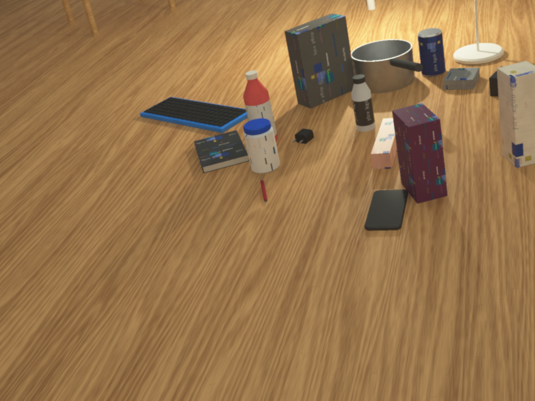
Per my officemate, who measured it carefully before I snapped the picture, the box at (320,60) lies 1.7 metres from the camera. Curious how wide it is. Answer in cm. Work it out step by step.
Depth = 170.0 cm (given)
Edges: (291, 66), (351, 55)
Span in the image = sqrt((351 - 291)^2 + (66 - 55)^2) = 61 px
Focal length: about 760 px
Physical span = depth * span in the image / focal length = 170.0 * 61 / 760 = 13.6 cm
